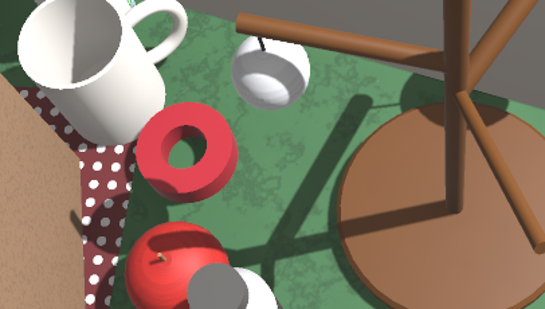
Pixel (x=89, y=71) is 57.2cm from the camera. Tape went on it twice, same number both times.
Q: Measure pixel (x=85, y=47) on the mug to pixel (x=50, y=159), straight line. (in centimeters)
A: 8.3cm.
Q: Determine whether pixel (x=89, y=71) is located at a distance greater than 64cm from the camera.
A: No.
